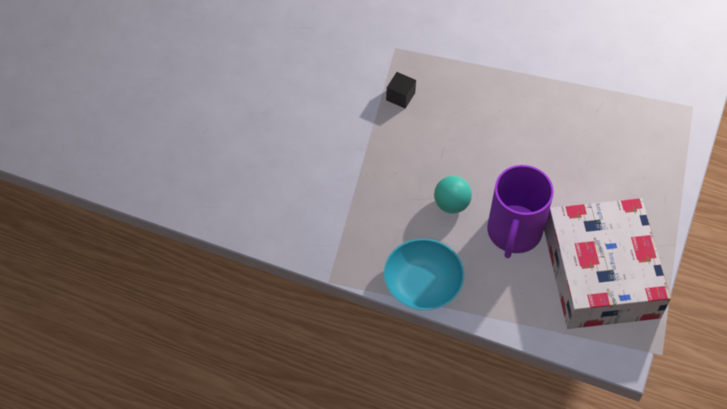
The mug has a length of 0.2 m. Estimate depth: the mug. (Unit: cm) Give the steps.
True span ~ 20.0 cm (given)
Edges: (511, 256), (529, 165)
Span in pixels = sqrt((529 - 511)**2 + (256 - 165)**2) = 93 px
Focal length ~ 1250 px
Depth = focal length * true span / span in pixels = 1250 * 20.0 / 93 = 268.8 cm
